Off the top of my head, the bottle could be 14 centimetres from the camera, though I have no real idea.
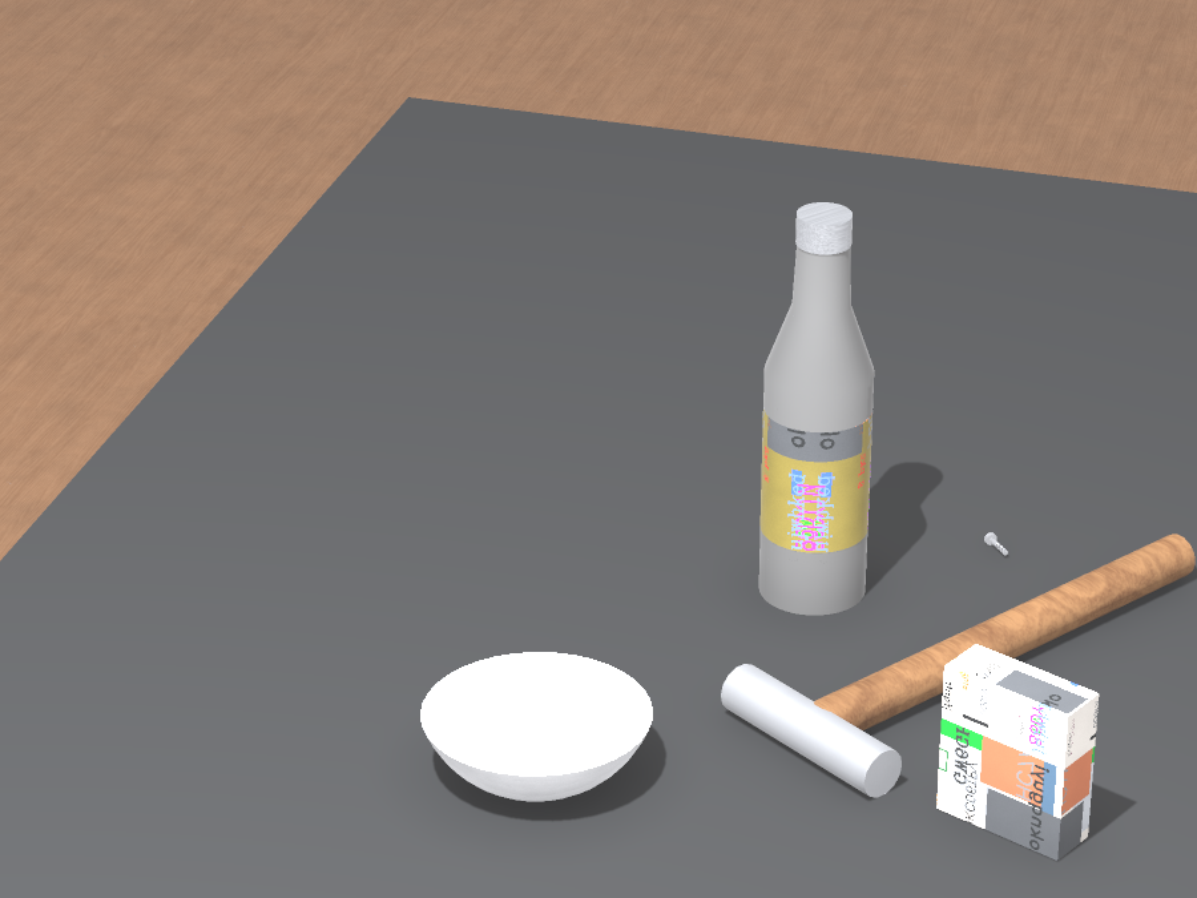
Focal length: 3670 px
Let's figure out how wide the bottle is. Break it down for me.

Depth ≈ 199.0 cm
Edges: (764, 407), (872, 410)
Span in pixels = √((872 − 764)² + (410 − 407)²) = 108 px
Actual span = depth × span in pixels ÷ focal length = 199.0 × 108 ÷ 3670 = 5.9 cm
